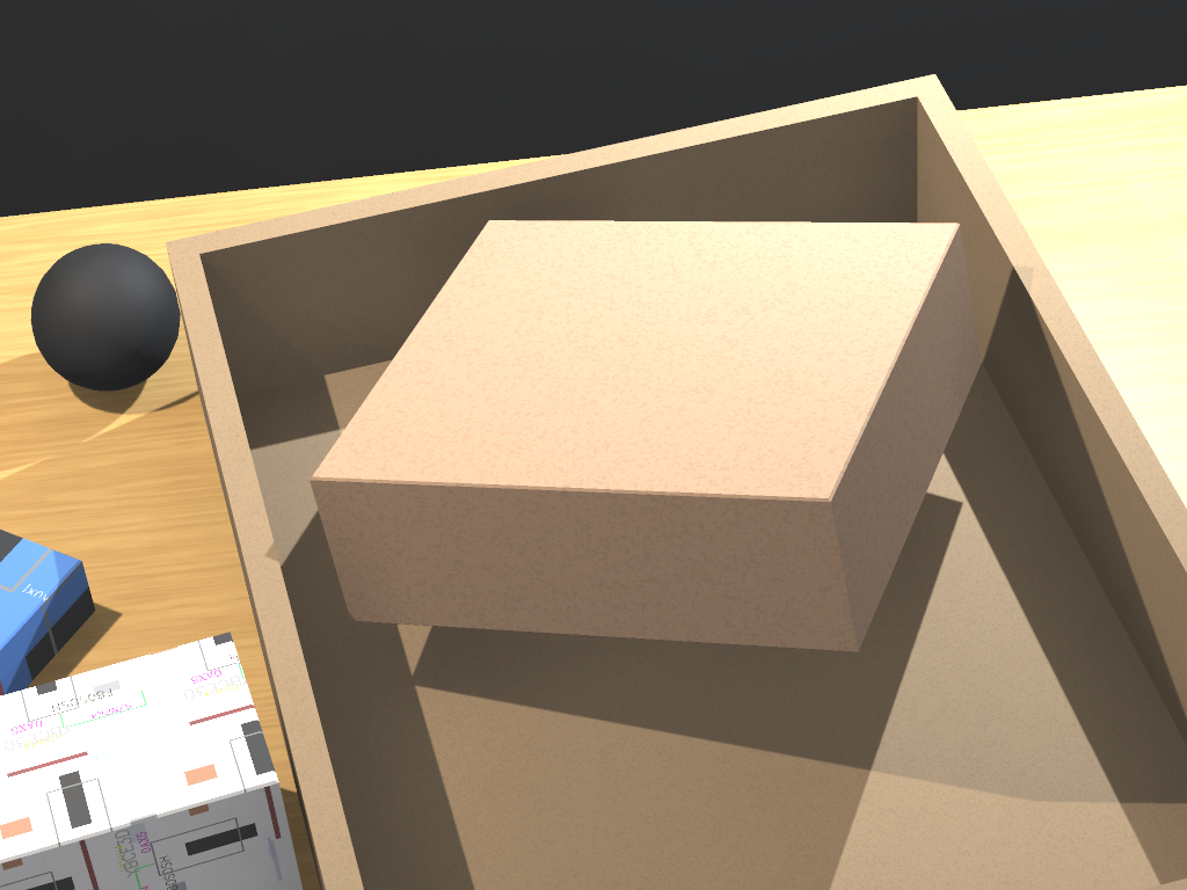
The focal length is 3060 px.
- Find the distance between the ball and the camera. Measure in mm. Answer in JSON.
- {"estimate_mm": 1150}
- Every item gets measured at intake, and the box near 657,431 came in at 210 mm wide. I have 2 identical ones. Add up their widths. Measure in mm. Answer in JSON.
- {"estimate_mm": 420}
